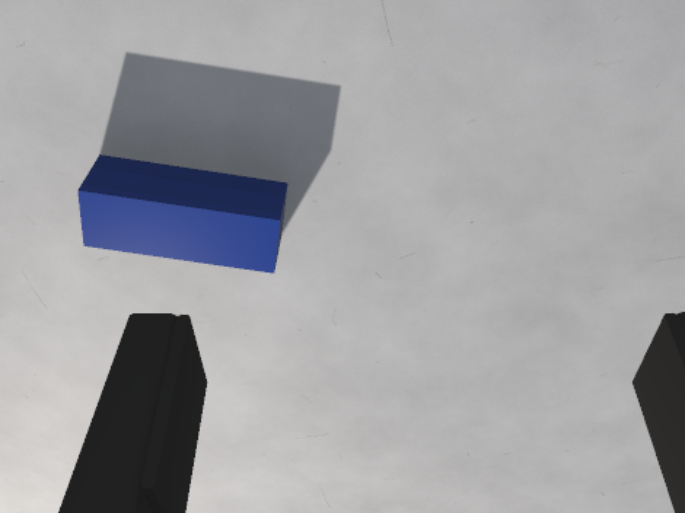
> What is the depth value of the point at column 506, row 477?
Measured from the camera, the point at column 506, row 477 is 0.519 meters away.
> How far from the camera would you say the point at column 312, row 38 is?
The range from the camera to the point at column 312, row 38 is 0.319 meters.
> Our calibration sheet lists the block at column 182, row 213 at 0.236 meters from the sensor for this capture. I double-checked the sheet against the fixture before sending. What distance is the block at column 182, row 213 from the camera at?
Relative to the camera, the block at column 182, row 213 sits at a depth of 0.236 meters.
